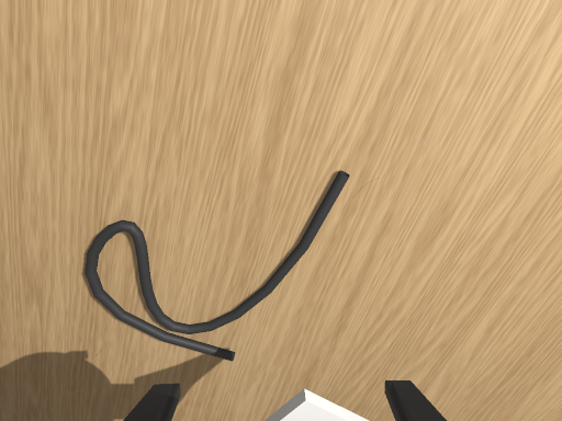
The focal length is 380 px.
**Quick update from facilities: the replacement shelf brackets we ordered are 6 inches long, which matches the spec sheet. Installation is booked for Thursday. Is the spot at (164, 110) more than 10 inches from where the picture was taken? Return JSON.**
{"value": false}

